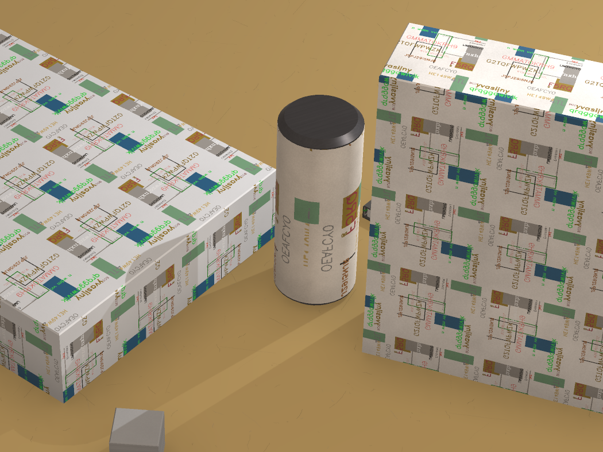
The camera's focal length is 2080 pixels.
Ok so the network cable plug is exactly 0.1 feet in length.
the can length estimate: 0.5 feet
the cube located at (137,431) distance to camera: 4 feet
